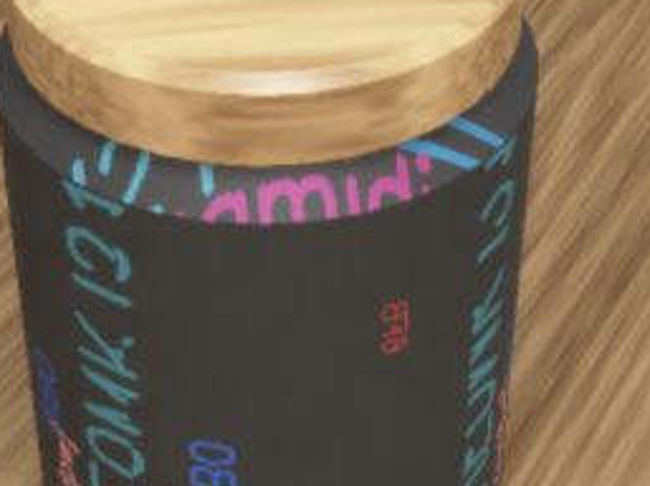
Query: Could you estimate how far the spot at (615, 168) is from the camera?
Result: Its depth is about 0.473 m.
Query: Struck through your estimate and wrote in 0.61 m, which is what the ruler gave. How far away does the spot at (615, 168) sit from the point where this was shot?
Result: That's 0.61 m.
